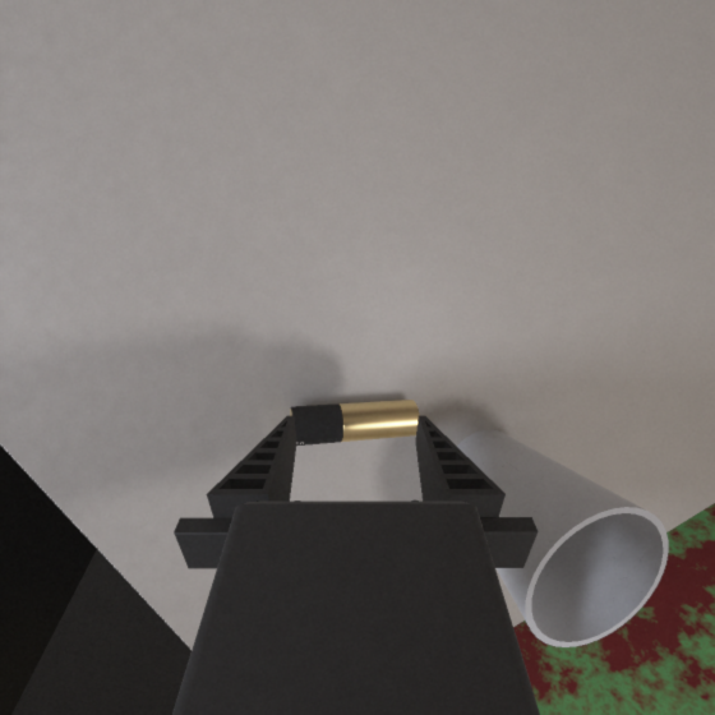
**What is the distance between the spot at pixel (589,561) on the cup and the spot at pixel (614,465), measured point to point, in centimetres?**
11.3 cm.

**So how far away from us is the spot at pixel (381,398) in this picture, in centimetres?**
23 cm.

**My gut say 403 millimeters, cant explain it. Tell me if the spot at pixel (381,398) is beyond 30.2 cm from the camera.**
No.

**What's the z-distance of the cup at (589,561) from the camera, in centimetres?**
20.9 cm.

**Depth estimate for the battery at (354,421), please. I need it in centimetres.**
20.7 cm.

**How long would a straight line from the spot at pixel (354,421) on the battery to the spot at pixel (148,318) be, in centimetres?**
11.4 cm.

